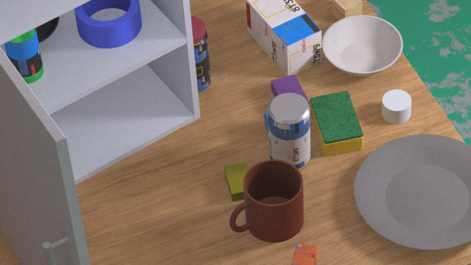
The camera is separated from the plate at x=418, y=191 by 2.56 m.
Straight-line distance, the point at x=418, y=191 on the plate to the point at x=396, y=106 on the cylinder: 0.16 m.
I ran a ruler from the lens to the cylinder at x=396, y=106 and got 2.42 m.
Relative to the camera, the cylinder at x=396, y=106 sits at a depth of 2.42 m.
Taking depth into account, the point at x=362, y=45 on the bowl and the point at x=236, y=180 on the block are 0.34 m apart.
